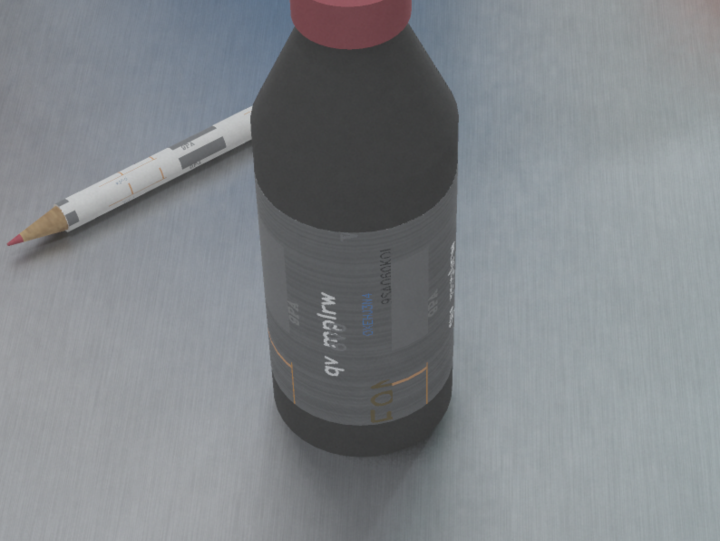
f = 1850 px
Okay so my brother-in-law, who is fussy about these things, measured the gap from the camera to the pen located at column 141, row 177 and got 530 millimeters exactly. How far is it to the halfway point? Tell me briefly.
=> That comes to 265 millimeters.
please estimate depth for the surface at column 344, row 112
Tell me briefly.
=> That's 394 millimeters.
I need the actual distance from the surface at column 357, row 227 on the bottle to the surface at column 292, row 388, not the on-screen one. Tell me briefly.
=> It comes to 67 millimeters.
